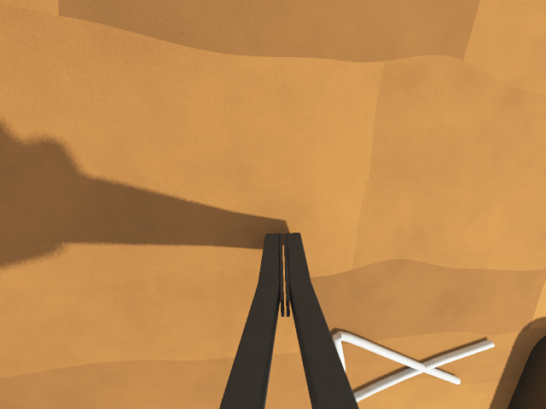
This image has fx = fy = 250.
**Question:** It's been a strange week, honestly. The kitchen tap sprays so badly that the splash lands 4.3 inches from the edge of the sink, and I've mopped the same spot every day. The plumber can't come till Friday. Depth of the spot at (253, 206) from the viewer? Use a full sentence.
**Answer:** The camera is separated from the spot at (253, 206) by 4.5 inches.

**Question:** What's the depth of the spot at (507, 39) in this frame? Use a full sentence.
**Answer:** The distance from the camera to the spot at (507, 39) is 4.5 inches.

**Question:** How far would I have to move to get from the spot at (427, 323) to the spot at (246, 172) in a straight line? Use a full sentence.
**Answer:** The vector from the spot at (427, 323) to the spot at (246, 172) has a length of 5.9 inches.

